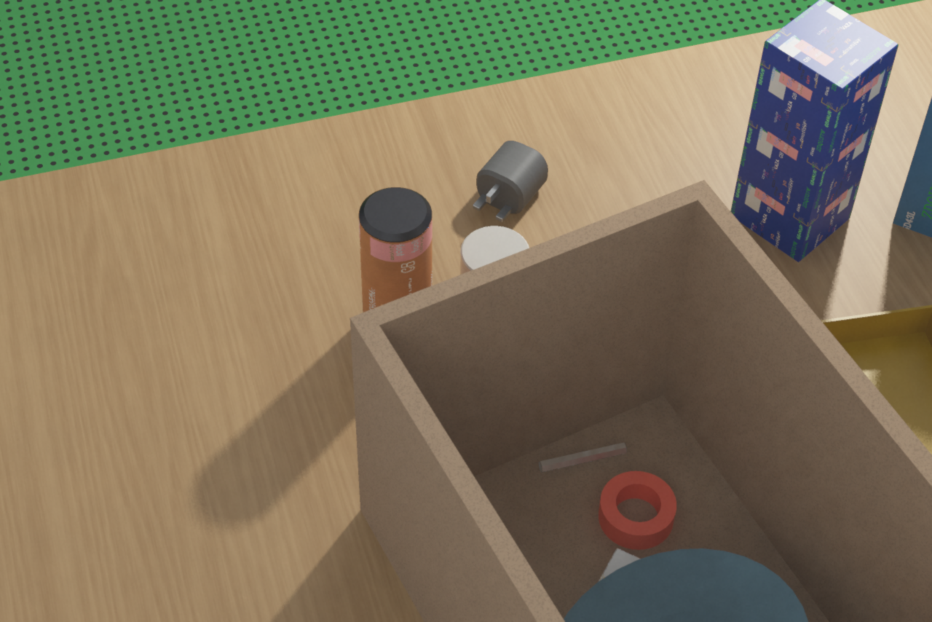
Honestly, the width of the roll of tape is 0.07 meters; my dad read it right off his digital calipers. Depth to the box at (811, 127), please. Roughly 1.73 meters.
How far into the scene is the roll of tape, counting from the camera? Roughly 1.62 meters.
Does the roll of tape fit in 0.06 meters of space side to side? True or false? False.
